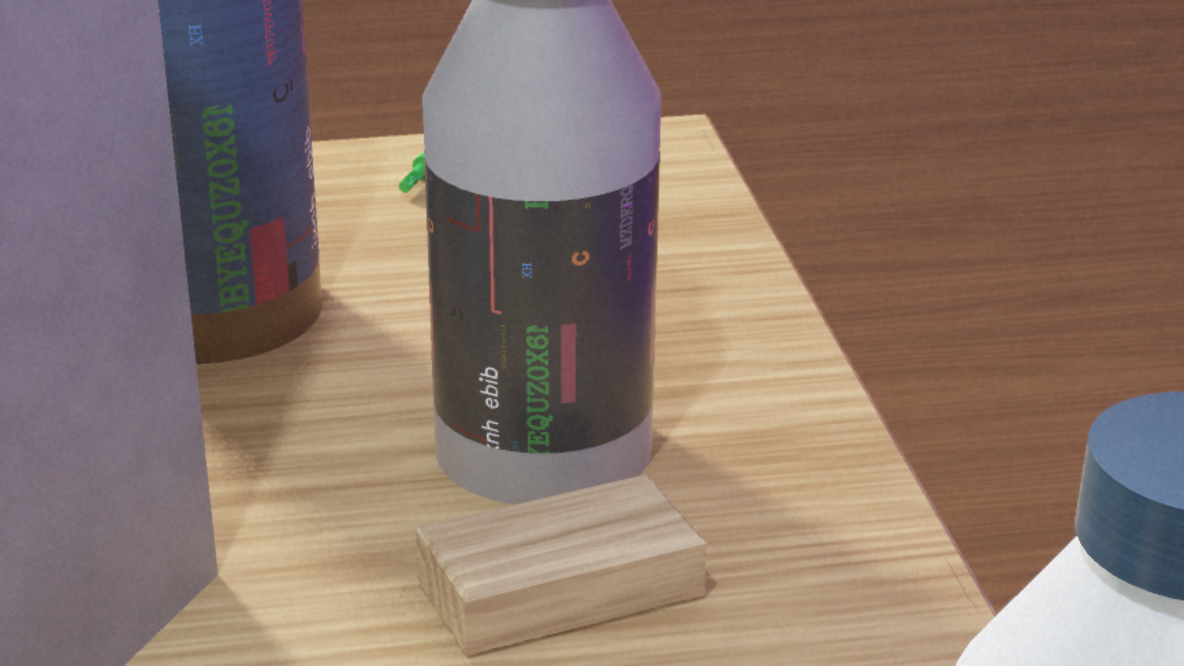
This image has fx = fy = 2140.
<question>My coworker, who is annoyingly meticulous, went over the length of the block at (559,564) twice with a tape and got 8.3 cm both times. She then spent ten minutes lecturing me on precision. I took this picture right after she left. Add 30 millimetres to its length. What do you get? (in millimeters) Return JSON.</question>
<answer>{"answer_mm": 113}</answer>
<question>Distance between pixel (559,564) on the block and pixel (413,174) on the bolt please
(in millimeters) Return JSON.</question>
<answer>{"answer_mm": 319}</answer>
